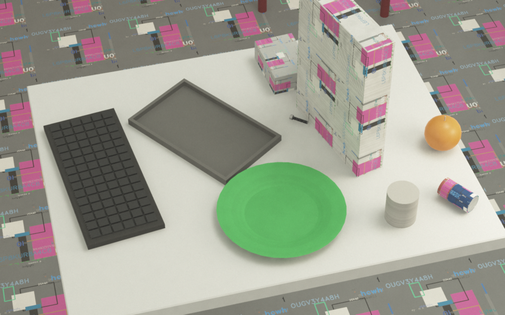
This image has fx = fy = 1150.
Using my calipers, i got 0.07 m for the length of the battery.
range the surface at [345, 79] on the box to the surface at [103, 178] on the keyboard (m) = 0.46
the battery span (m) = 0.07
